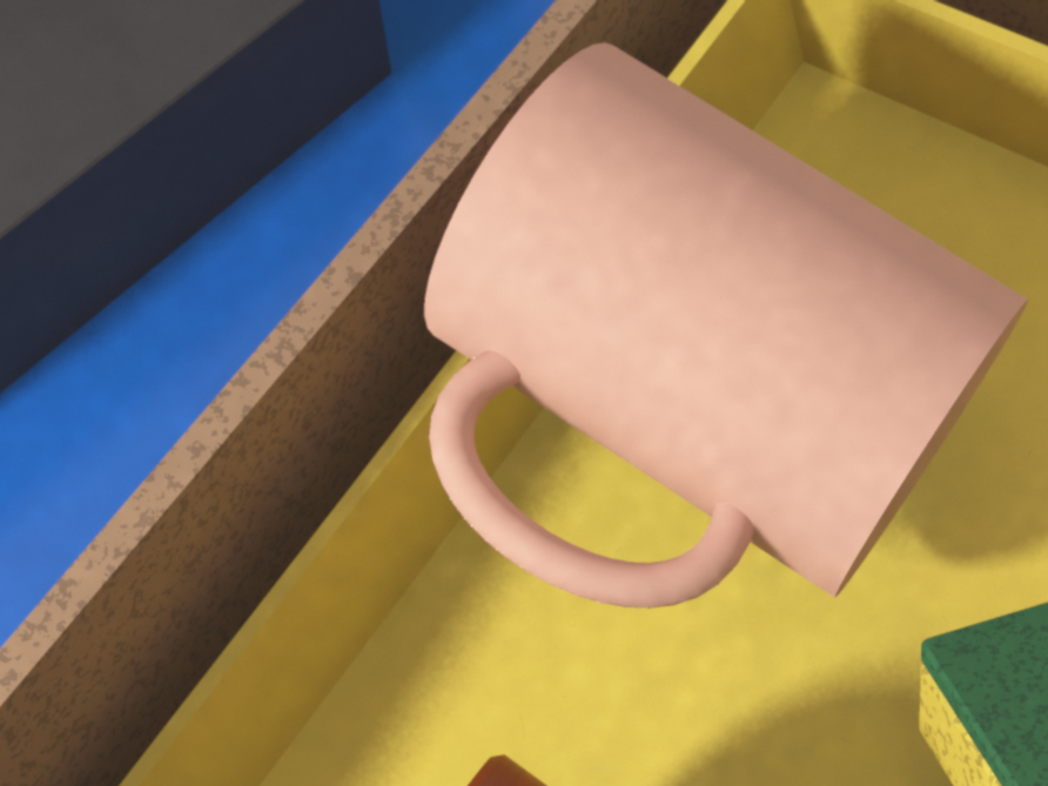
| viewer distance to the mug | 38.7 centimeters. |
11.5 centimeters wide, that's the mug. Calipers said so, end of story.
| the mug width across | 11.5 centimeters. |
